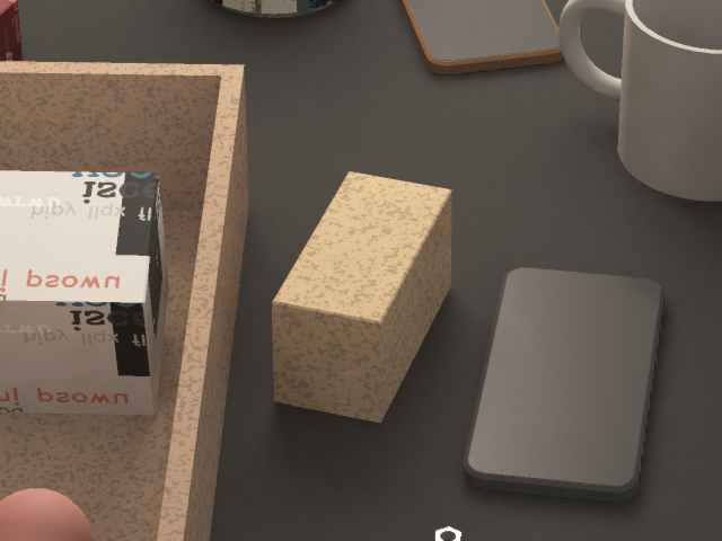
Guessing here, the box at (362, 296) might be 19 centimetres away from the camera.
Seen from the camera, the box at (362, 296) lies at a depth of 123 centimetres.
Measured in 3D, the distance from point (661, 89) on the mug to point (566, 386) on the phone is 17 centimetres.
